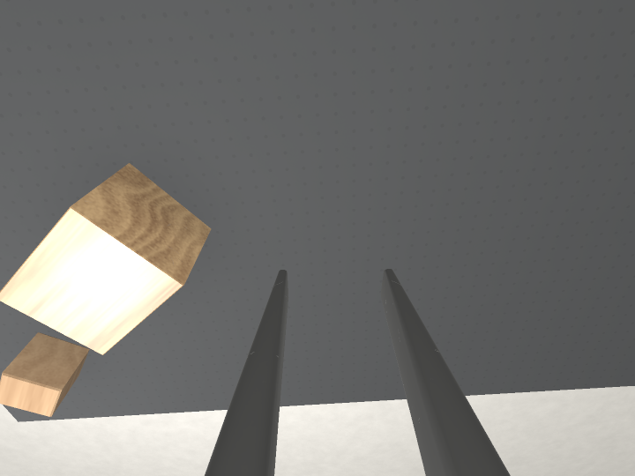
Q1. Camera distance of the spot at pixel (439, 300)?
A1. 228mm

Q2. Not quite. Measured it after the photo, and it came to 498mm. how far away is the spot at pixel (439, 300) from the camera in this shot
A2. 498mm

